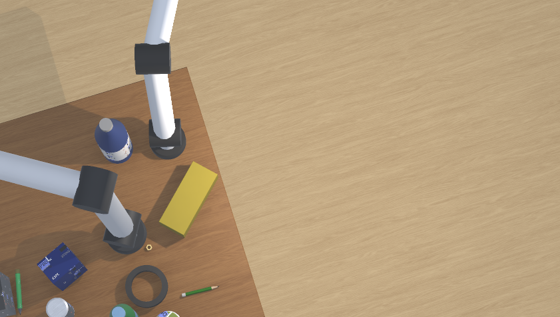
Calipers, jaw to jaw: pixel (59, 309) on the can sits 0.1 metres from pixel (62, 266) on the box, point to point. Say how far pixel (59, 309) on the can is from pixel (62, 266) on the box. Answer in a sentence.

The segment joining pixel (59, 309) on the can and pixel (62, 266) on the box has a length of 0.1 metres.

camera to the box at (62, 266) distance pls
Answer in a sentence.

The distance from the camera to the box at (62, 266) is 3.5 metres.

